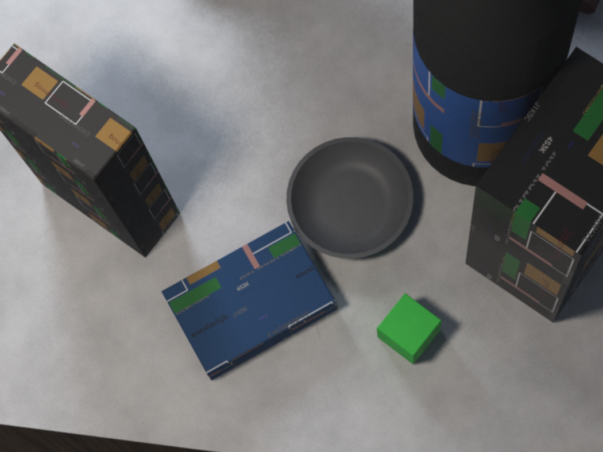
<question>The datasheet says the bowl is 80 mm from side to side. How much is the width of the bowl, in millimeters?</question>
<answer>80 mm</answer>
